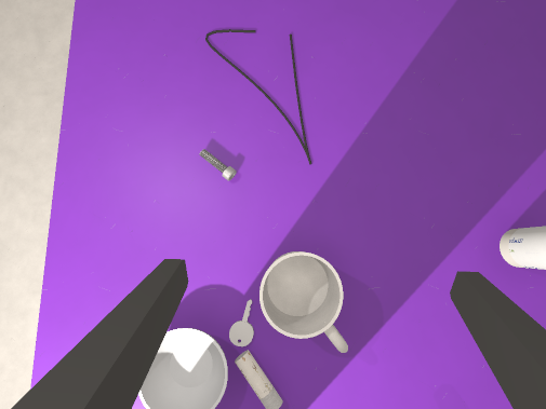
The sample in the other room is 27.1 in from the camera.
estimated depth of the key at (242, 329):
13.2 in
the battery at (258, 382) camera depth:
12.3 in
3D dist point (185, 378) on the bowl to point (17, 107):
55.4 in
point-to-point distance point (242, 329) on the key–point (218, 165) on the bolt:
7.5 in
